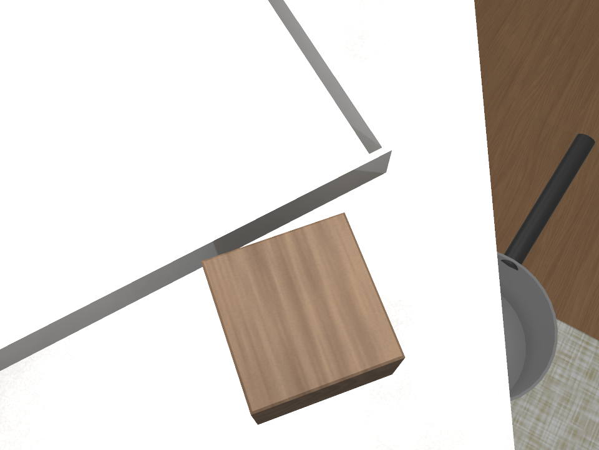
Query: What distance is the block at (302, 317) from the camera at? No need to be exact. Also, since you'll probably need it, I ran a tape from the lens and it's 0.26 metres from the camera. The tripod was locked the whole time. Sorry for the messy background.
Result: 0.26 metres
